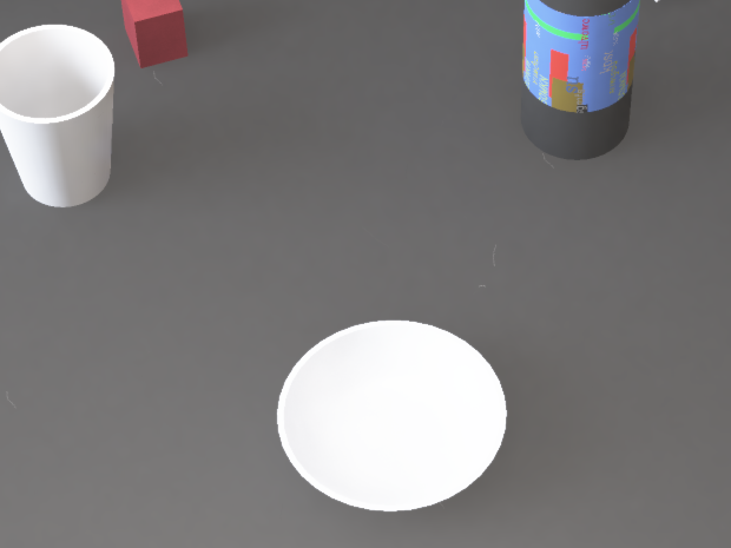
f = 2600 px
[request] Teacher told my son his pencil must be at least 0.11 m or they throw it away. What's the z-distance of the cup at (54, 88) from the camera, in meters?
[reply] 1.4
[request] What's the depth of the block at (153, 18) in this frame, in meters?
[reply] 1.4
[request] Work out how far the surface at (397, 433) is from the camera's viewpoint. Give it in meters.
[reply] 1.3
